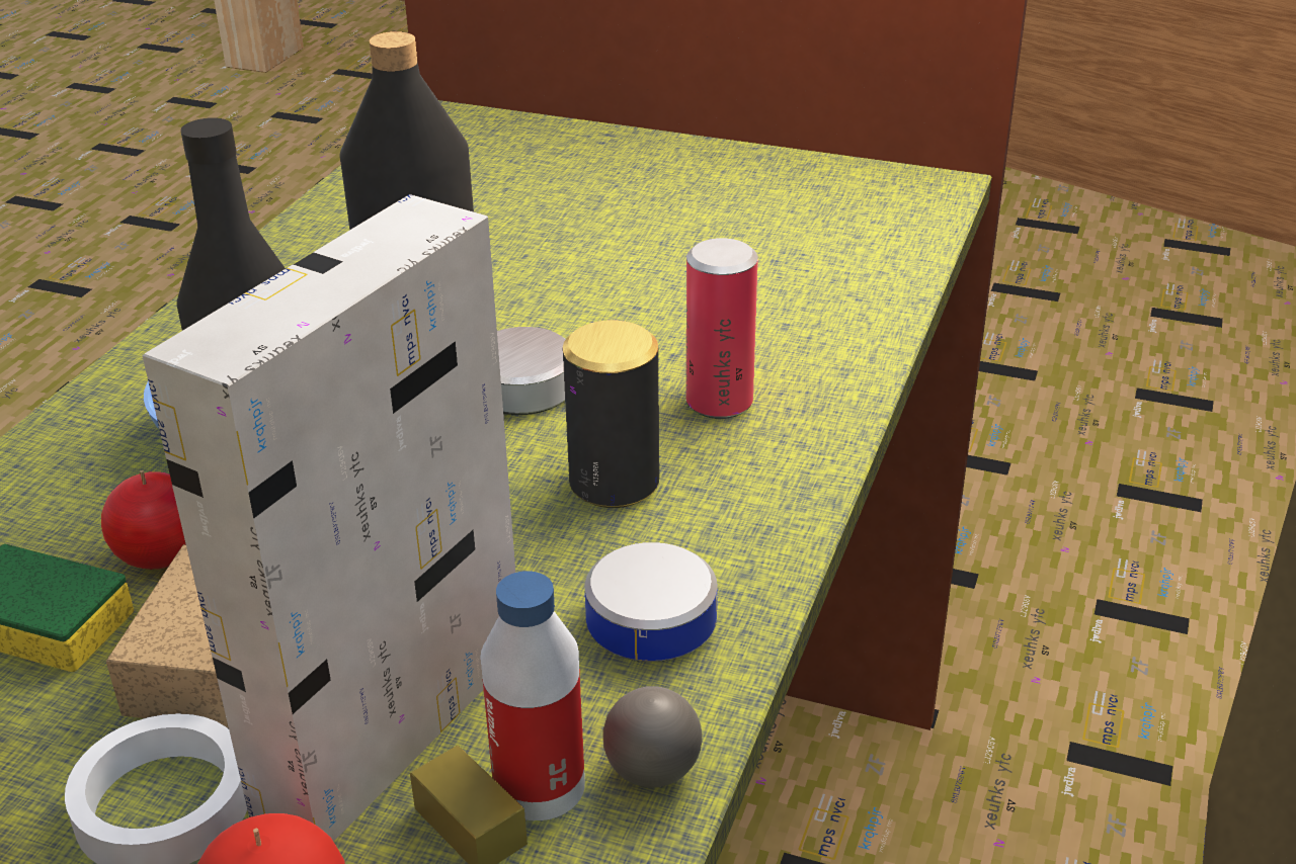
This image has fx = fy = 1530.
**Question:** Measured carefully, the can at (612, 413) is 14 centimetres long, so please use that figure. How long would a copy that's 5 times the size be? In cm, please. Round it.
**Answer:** 70 centimetres.

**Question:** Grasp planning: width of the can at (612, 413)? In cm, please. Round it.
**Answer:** Around 7 centimetres.

